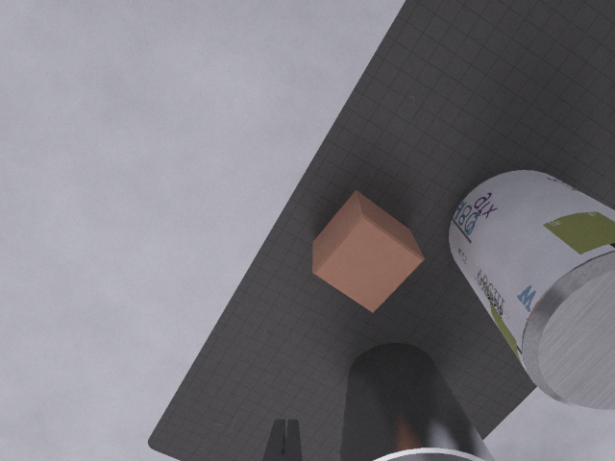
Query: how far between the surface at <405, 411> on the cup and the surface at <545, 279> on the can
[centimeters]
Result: approx. 10.8 cm
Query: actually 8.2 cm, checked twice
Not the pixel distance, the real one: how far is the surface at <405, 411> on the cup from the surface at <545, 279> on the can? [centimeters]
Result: 8.2 cm
